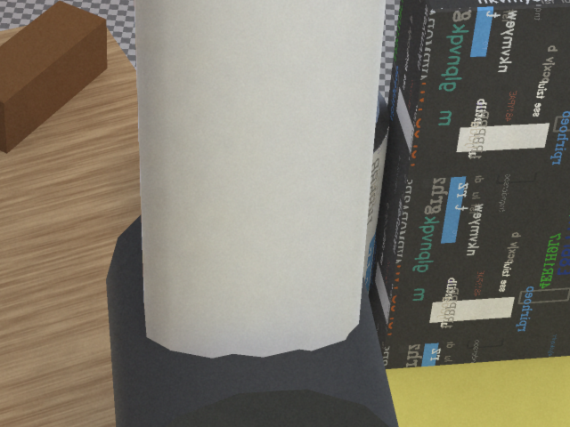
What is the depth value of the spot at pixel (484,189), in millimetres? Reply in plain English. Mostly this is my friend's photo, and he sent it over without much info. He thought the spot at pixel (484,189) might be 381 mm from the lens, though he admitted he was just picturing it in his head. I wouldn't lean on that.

I'd estimate 614 mm.

